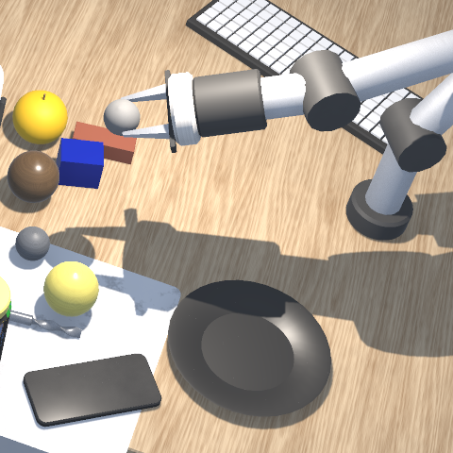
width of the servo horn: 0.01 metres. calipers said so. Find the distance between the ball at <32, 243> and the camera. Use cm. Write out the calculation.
Physical size ≈ 4.2 cm
Edges: (15, 243), (49, 243)
Apparent size = 49 - 15 = 34 px
Focal length ≈ 1620 px
Depth = focal length · physical size / apparent size = 1620 · 4.2 / 34 = 200.1 cm
